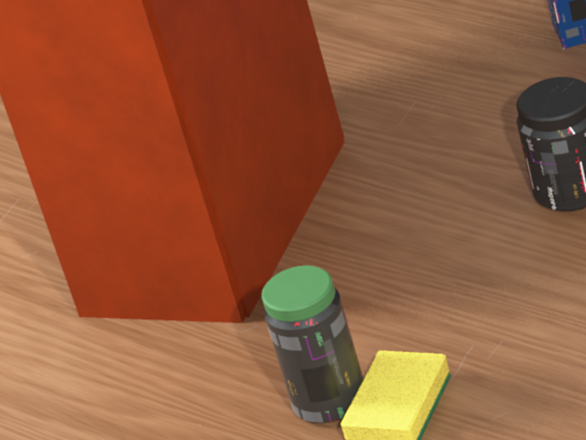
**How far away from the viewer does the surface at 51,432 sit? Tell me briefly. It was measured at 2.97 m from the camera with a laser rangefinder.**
Depth: 2.97 m.

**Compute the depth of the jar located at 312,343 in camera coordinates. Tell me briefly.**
Depth: 2.8 m.

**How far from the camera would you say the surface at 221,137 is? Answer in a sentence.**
The camera is 2.98 m from the surface at 221,137.

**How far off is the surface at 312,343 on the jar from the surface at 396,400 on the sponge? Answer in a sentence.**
It comes to 0.11 m.

